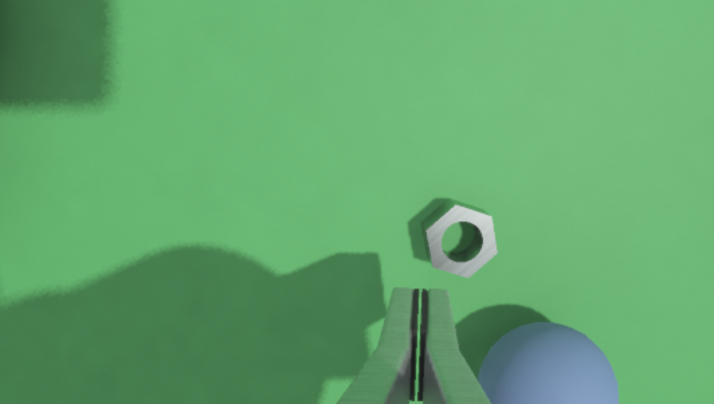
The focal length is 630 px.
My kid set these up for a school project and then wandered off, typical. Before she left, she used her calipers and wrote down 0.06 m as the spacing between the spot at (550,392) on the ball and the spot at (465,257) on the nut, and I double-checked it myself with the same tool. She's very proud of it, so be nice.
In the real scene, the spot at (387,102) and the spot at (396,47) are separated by 0.021 m, point to point.
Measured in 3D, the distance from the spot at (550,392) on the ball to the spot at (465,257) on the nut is 0.06 m.
